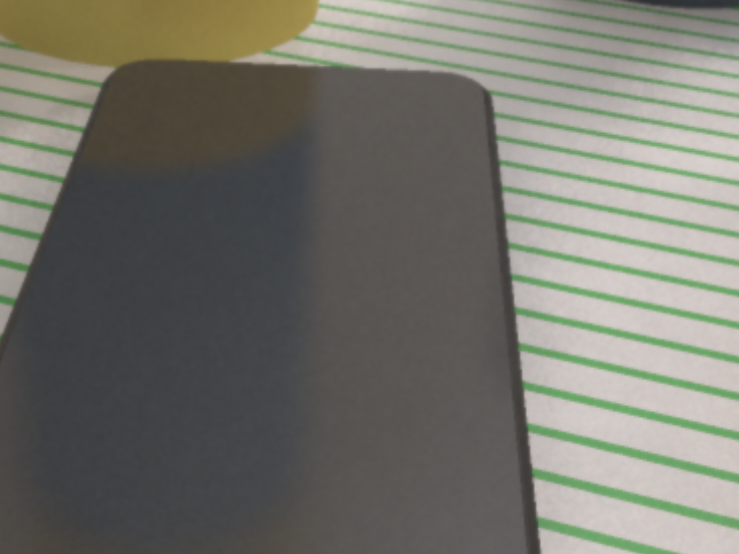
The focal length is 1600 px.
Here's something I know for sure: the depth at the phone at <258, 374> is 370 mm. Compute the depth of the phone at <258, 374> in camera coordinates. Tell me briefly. You said it's 370 mm.
